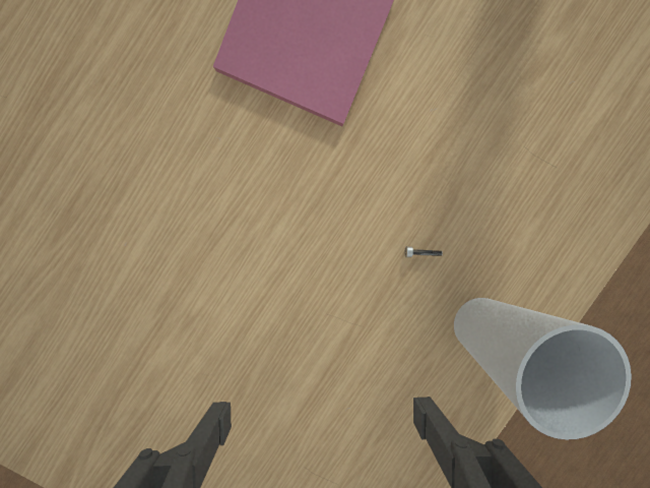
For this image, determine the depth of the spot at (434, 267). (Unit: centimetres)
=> That's 27.8 cm.
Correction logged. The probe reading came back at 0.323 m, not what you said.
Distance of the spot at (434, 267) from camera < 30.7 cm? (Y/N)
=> N
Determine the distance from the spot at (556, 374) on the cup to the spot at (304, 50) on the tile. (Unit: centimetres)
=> I get 34.9 cm.
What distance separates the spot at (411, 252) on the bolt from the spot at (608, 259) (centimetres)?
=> It comes to 20.9 cm.
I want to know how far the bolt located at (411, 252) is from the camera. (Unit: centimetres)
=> 30.9 cm from the camera.
